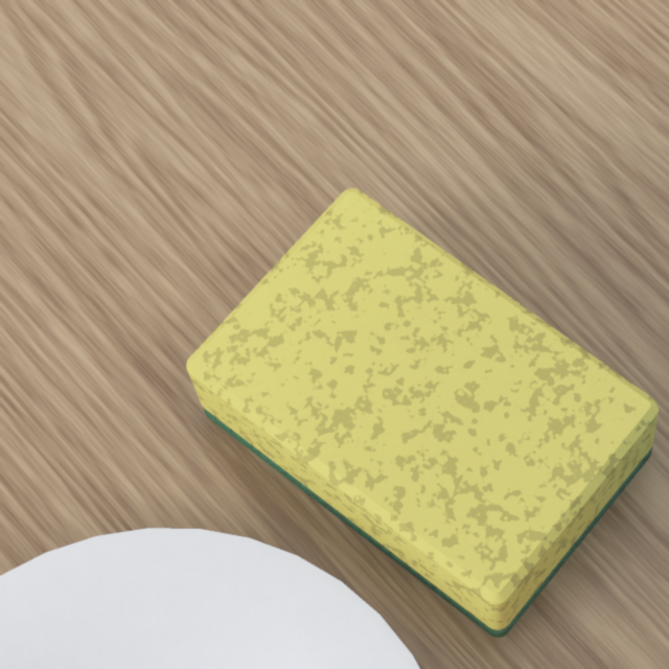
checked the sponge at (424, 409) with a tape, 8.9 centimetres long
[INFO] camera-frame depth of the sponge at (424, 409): 41.1 centimetres.
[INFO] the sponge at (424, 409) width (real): 6 centimetres.
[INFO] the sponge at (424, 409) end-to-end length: 8.9 centimetres.
